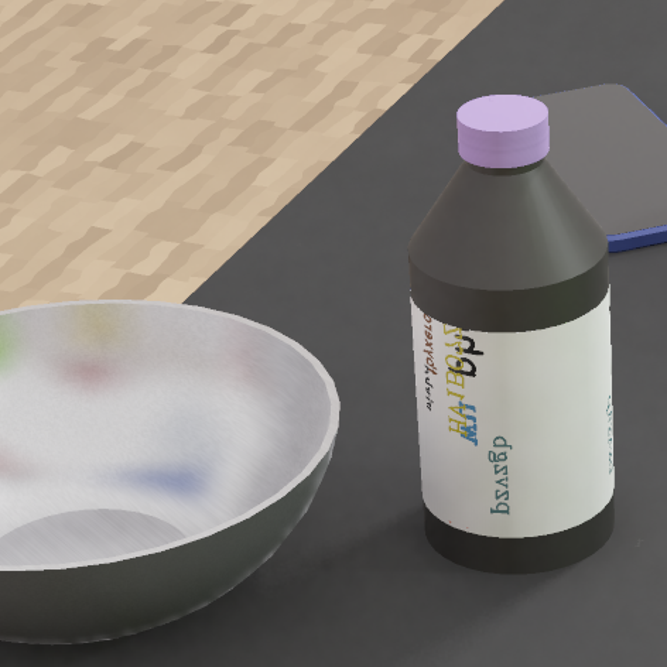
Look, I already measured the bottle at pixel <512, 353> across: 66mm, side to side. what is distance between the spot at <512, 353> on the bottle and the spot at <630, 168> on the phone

323mm.

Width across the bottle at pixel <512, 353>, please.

66mm.

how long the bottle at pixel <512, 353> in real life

165mm.

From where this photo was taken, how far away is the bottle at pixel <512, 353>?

1031mm.

